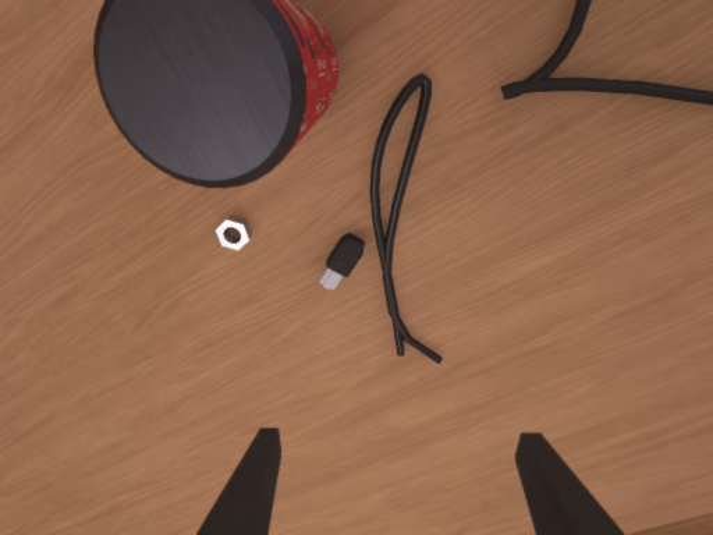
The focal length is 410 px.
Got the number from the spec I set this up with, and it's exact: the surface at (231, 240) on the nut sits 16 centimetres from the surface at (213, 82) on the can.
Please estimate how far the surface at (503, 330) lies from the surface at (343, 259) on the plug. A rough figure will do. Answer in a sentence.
The Euclidean distance from the surface at (343, 259) on the plug to the surface at (503, 330) measures 13 centimetres.
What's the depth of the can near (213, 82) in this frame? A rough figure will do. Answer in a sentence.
The can near (213, 82) is at a depth of 12 centimetres.
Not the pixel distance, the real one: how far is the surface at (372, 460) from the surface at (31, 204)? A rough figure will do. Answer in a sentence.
Measured point to point, the surface at (372, 460) and the surface at (31, 204) are 34 centimetres apart.
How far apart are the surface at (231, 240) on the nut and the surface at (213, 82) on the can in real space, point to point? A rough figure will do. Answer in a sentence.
The distance from the surface at (231, 240) on the nut to the surface at (213, 82) on the can is 16 centimetres.
